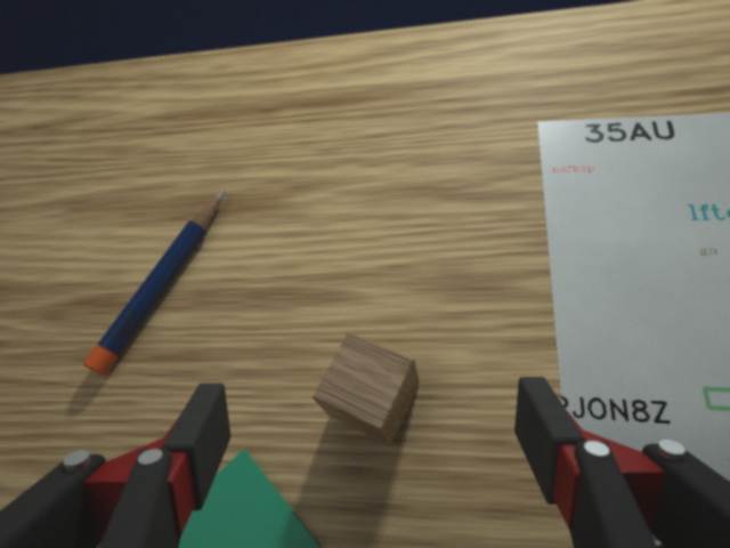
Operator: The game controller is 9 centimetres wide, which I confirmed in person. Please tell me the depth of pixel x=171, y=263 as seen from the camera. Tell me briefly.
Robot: Roughly 23 centimetres.
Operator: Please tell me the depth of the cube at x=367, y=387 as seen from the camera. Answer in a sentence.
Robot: Its depth is about 17 centimetres.
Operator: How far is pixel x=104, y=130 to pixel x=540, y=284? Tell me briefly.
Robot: Around 26 centimetres, point to point.
